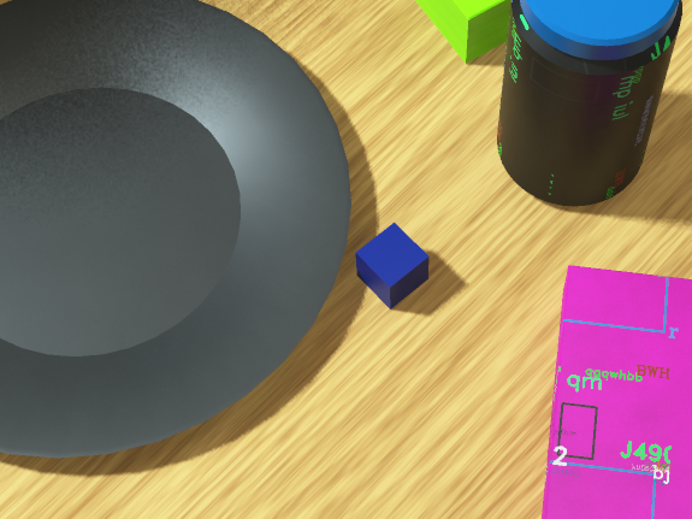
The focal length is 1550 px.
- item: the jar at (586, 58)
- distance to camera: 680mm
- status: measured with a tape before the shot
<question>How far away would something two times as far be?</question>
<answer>1360mm.</answer>
